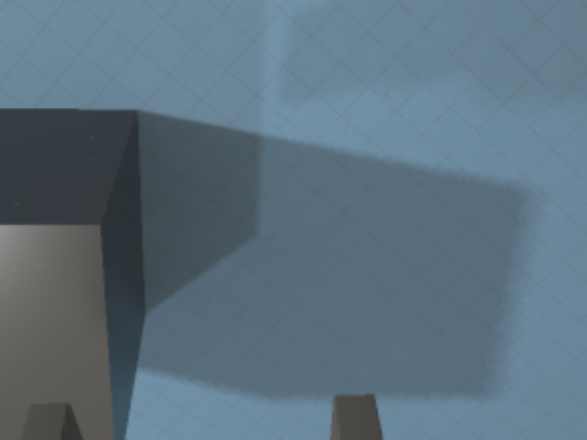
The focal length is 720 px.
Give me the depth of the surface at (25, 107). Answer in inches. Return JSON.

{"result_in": 7}

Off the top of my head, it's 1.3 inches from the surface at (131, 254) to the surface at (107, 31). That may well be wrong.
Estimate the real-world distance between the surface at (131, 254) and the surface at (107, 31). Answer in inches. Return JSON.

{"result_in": 2.1}

